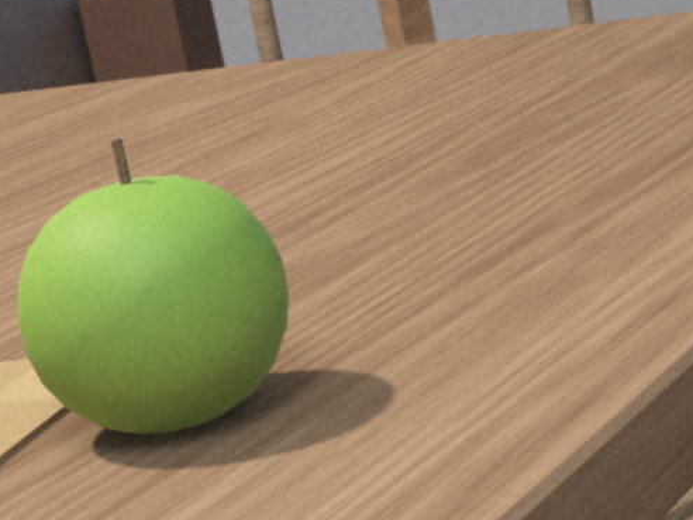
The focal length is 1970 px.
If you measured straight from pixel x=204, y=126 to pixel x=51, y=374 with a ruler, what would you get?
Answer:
45.3cm
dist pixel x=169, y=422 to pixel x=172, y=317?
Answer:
2.7cm
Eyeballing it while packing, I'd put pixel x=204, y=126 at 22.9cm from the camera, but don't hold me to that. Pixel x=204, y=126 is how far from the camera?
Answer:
87.2cm
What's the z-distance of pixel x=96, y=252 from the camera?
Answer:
41.7cm
